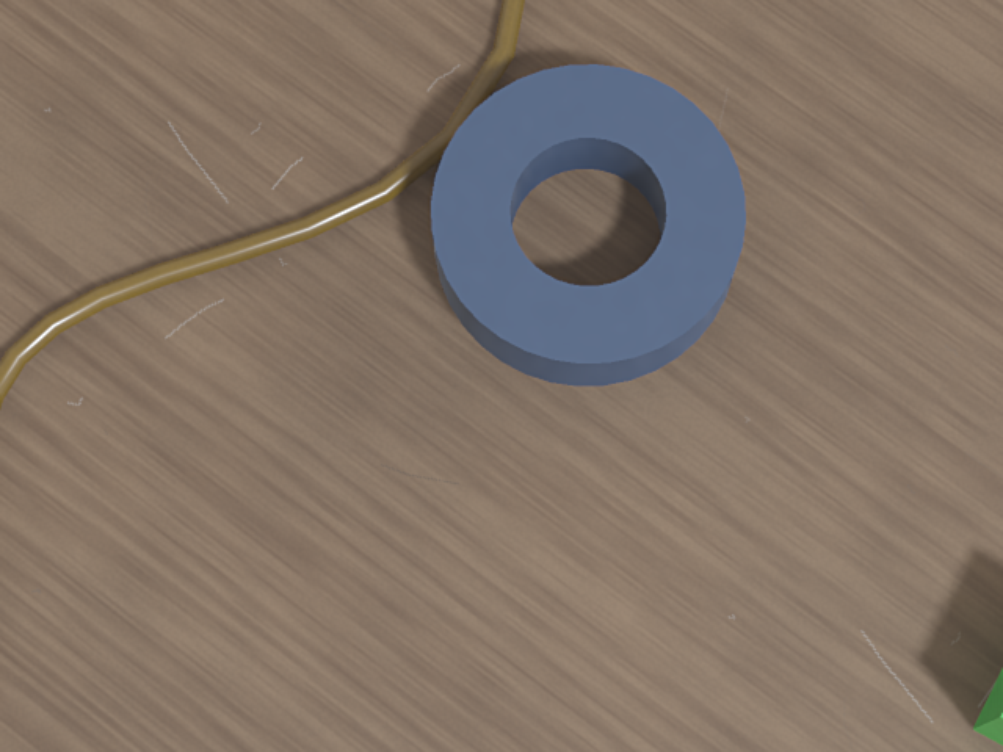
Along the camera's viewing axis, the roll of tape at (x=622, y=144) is 44.8 centimetres out.
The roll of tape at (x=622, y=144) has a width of 6.4 centimetres.
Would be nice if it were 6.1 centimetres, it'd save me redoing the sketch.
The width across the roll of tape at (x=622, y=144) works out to 6.4 centimetres.
